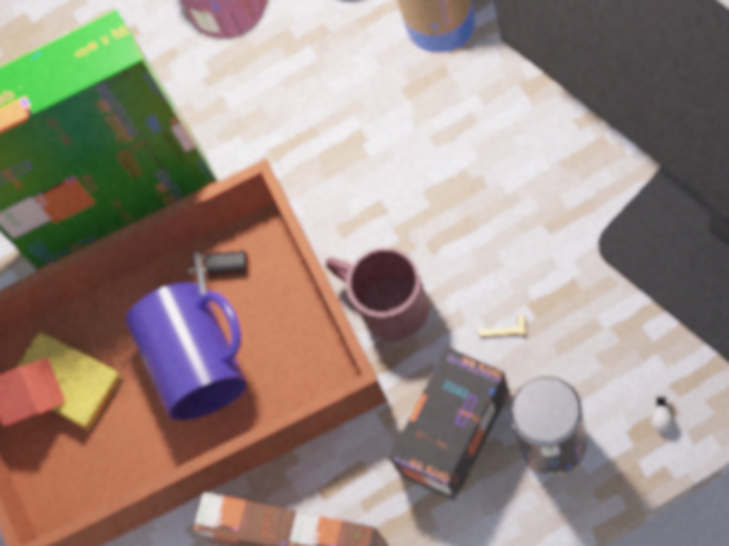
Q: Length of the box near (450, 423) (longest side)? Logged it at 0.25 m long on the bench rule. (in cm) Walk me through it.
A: Actual size = 25.0 cm (your figure)
Answer: 25.0 cm
